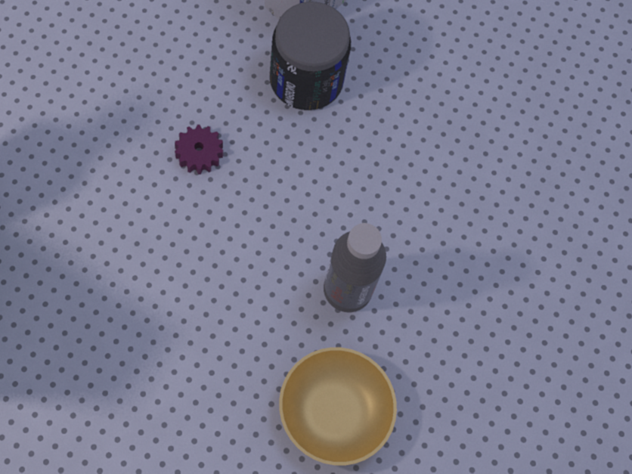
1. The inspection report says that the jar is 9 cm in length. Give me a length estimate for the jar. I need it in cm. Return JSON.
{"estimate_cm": 9}
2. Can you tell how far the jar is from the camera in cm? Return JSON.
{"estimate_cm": 83.3}
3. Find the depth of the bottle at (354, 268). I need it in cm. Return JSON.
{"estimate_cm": 75.1}
